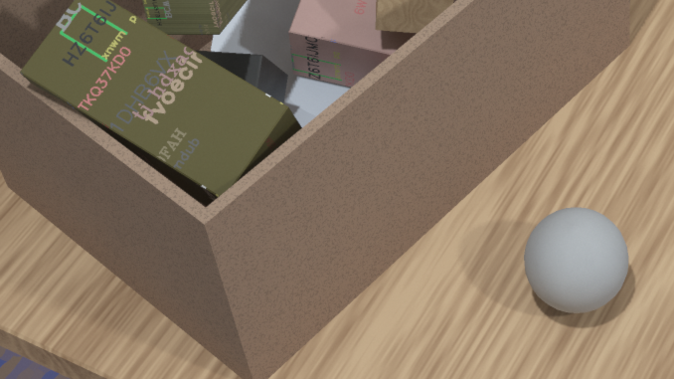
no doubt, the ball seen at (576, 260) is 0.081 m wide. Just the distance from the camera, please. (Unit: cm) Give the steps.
True size: about 8.1 cm (from the question)
Opposite edges: (524, 260), (627, 260)
Size in the image = 627 - 524 = 103 px
Focal length: about 1590 px
Distance from the camera = focal length * true size / size in the image = 1590 * 8.1 / 103 = 125.0 cm
